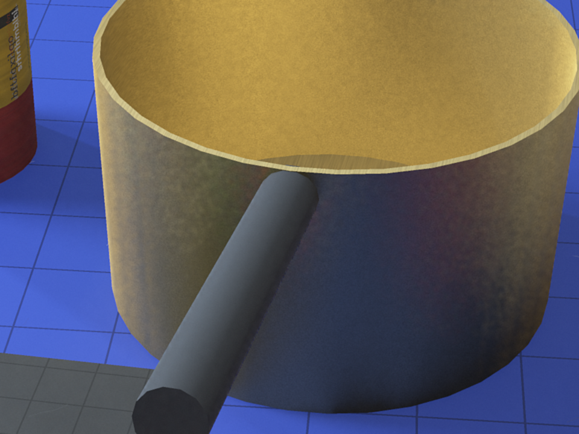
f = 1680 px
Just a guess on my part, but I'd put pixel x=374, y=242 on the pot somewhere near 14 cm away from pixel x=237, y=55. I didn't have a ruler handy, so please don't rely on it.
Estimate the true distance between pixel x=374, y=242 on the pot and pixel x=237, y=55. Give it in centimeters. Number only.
19.3

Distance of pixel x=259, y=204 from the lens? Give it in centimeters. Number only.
57.9

